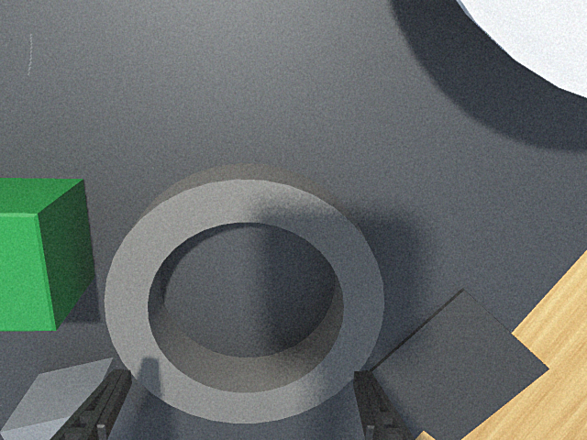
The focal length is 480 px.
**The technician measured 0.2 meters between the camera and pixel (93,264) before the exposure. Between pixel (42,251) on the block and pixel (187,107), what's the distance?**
Approximately 0.072 meters.

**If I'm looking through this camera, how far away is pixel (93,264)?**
0.2 meters.

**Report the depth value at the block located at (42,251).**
Approximately 0.154 meters.

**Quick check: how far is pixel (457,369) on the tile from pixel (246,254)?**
Approximately 0.116 meters.

